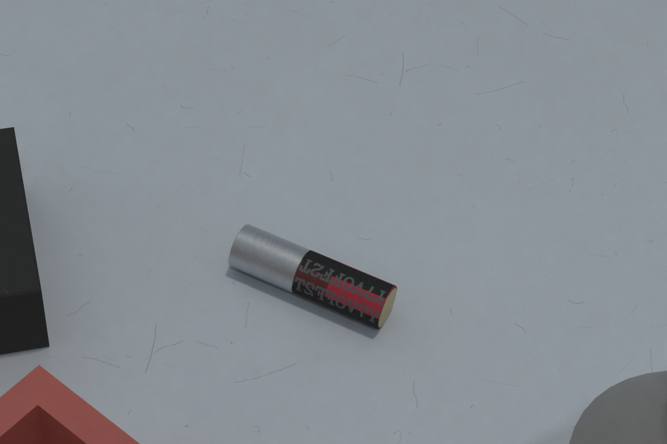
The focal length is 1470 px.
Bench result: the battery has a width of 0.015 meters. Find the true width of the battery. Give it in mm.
15 millimeters
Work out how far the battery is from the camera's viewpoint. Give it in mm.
Around 478 millimeters
